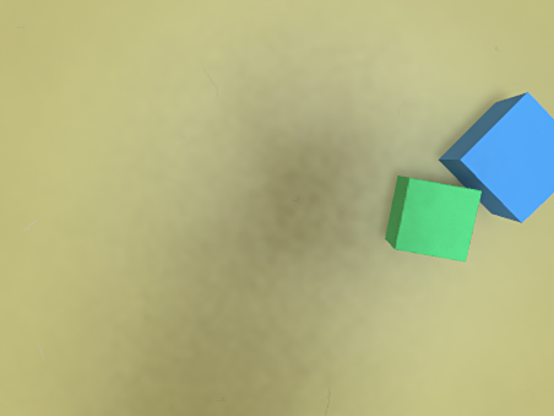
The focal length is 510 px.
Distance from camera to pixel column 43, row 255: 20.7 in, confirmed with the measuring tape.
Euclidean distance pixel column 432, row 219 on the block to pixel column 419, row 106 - 4.7 in
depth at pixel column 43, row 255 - 20.7 in
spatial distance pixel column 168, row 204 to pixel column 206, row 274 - 3.1 in
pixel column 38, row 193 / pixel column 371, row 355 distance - 14.6 in
